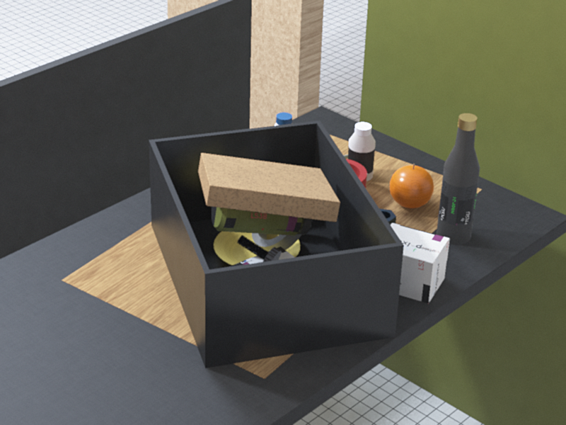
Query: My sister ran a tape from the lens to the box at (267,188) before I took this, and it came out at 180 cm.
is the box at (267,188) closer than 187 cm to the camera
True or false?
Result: True.
